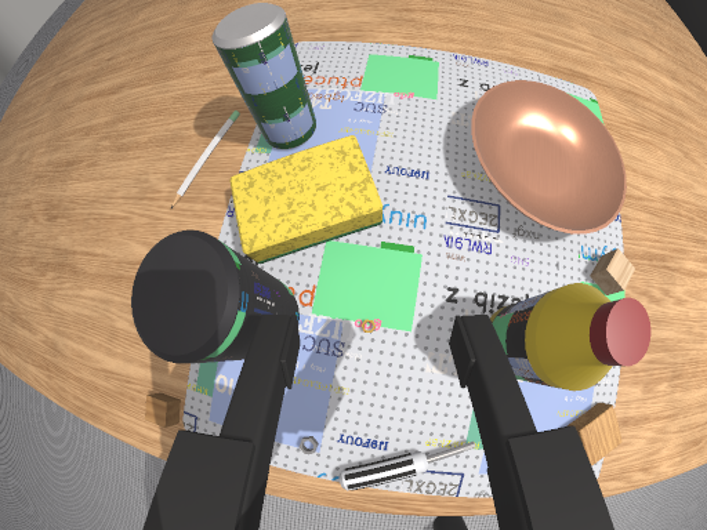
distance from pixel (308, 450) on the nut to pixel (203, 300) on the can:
15.8 cm
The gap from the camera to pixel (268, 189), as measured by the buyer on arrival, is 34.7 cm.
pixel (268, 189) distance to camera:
34.7 cm
